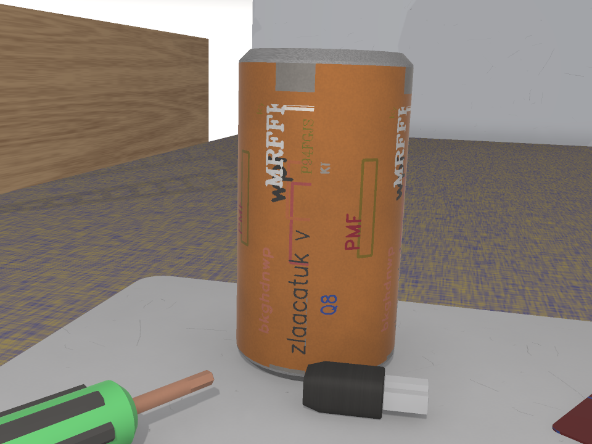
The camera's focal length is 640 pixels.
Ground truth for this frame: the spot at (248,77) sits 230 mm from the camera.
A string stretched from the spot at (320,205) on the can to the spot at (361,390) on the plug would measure 65 mm.
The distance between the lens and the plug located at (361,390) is 215 mm.
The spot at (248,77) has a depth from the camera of 230 mm.
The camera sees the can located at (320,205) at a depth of 225 mm.
